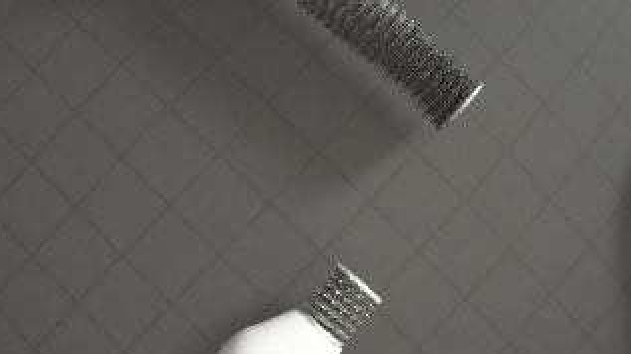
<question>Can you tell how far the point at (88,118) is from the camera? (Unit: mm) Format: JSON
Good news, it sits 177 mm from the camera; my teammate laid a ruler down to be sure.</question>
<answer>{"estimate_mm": 177}</answer>
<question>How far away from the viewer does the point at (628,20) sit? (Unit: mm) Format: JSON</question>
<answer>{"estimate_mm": 194}</answer>
